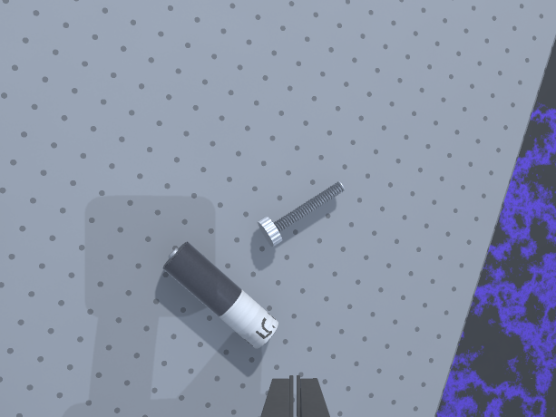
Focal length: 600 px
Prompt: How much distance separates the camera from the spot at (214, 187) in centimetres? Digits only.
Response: 24.5

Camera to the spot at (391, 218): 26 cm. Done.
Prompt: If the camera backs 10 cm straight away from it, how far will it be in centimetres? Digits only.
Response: 36

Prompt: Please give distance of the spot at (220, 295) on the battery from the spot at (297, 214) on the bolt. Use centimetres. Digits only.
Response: 4.5

